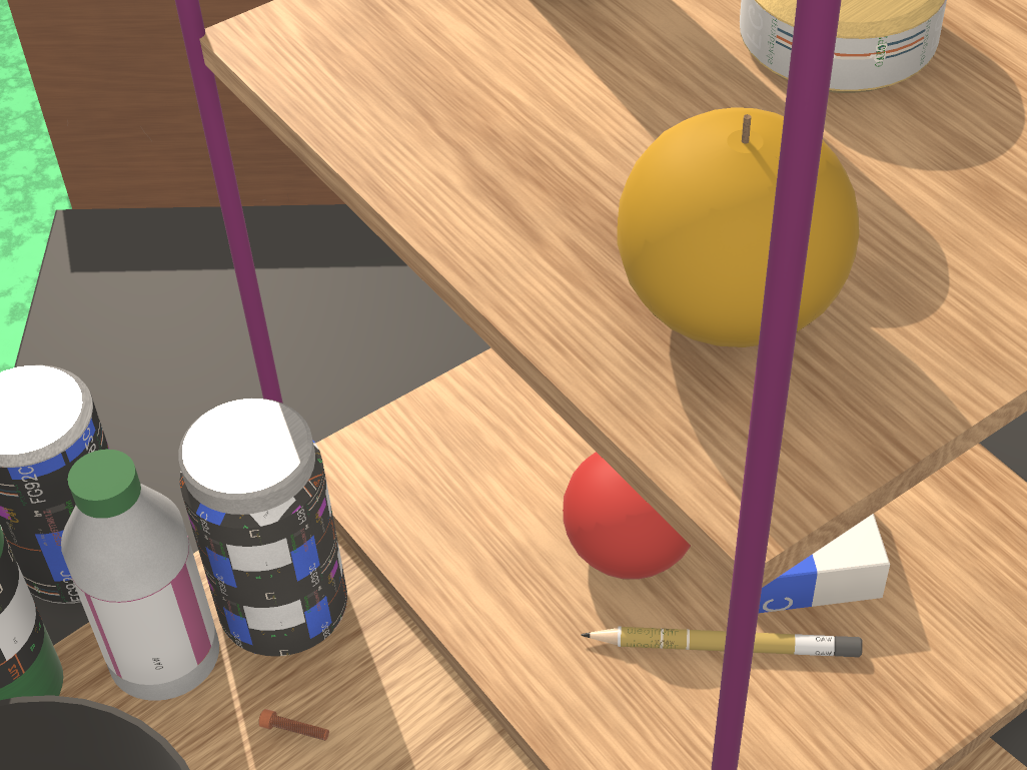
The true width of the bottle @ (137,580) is 55 mm.
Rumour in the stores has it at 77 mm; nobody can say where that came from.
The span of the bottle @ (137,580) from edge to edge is 55 mm.
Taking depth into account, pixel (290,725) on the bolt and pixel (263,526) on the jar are 115 mm apart.
